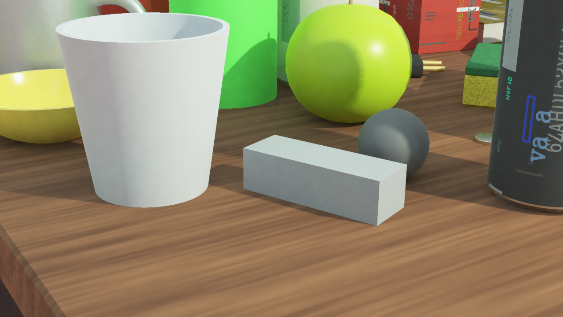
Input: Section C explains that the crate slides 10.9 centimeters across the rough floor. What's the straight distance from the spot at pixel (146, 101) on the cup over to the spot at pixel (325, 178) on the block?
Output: Around 8.5 centimeters
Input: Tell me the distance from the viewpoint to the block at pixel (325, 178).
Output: Around 34.4 centimeters
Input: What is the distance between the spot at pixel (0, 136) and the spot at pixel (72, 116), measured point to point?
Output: Around 6.3 centimeters
